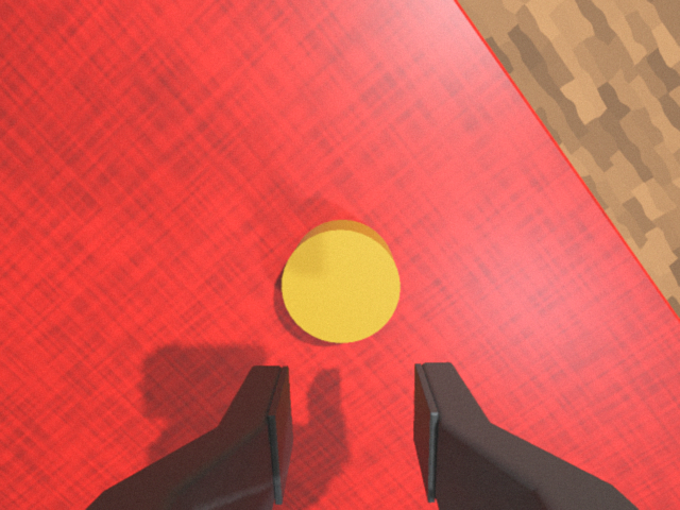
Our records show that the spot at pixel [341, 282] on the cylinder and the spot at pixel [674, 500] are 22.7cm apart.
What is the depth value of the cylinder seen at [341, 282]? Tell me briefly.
That's 17.7cm.
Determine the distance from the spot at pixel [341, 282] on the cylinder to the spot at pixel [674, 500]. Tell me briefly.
It's 22.7cm, as stated.
